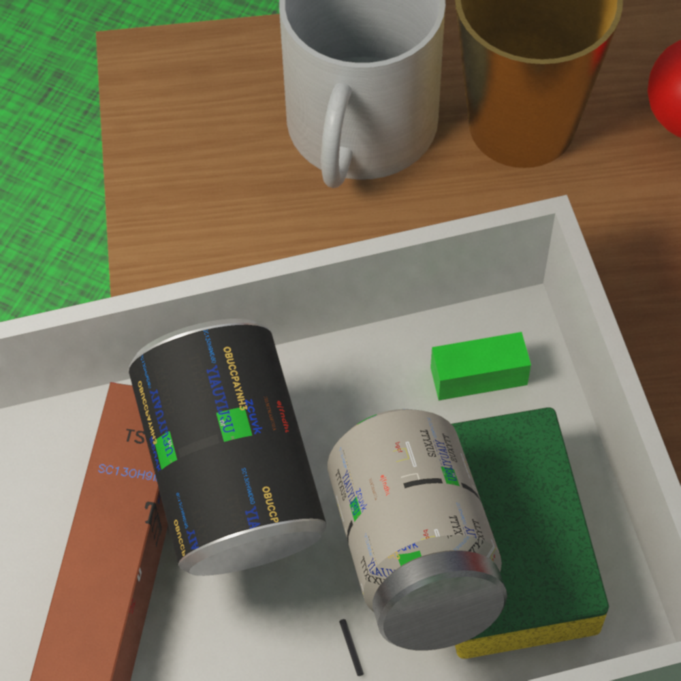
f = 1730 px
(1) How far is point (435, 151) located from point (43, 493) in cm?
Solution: Around 30.9 cm, point to point.
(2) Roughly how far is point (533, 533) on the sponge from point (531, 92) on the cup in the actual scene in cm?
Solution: ~24.5 cm
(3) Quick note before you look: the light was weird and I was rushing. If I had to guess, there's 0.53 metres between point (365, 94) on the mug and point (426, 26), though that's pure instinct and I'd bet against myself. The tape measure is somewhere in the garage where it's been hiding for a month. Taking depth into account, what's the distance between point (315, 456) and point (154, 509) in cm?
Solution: About 10.5 cm.
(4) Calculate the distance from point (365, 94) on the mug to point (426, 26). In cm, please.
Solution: Around 7.8 cm, point to point.
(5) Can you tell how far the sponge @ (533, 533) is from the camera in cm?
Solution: It's roughly 86.4 cm from the lens.
